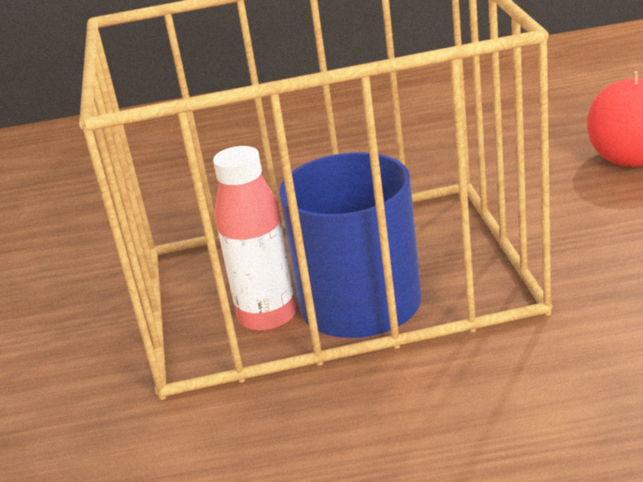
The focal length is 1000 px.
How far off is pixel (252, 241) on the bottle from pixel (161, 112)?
~0.14 m
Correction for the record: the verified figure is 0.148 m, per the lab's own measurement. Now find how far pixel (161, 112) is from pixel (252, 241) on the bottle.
0.148 m
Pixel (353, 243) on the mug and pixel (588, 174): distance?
~0.297 m
